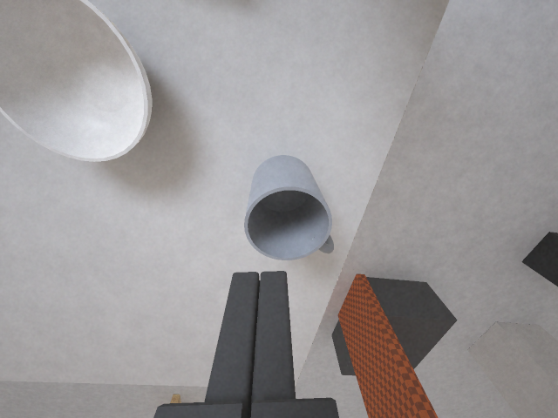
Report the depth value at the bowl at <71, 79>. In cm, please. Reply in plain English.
20.4 centimeters or so.

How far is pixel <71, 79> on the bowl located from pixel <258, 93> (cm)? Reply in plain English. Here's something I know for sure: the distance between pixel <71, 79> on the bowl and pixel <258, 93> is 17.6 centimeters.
The stated value is 17.6 centimeters.

